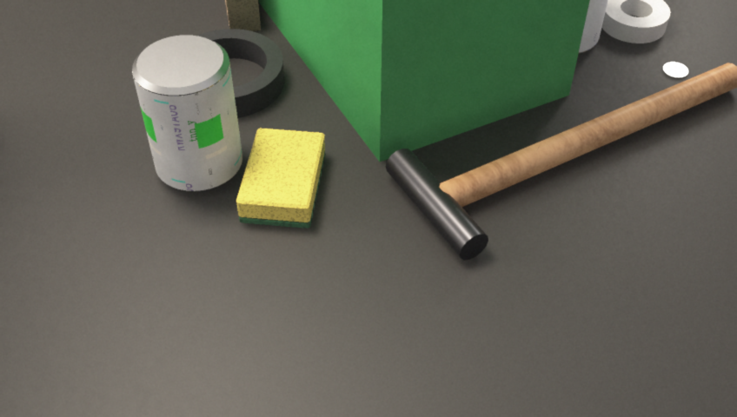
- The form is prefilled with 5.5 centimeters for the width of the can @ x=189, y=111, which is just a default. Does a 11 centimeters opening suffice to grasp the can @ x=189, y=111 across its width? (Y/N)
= Y
